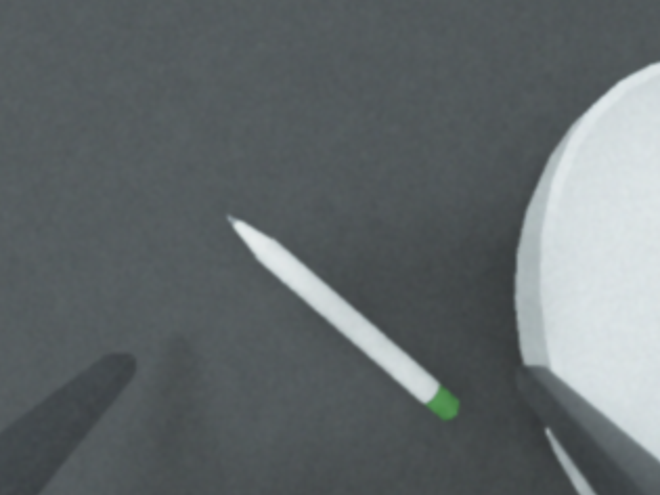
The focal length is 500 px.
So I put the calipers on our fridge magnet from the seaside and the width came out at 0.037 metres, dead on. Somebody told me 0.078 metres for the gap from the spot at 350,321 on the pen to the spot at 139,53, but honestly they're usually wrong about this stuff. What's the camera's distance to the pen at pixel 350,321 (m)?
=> 0.148
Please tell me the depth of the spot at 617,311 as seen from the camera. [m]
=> 0.174
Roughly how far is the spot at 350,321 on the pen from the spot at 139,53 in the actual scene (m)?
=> 0.108
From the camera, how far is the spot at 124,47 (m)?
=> 0.155
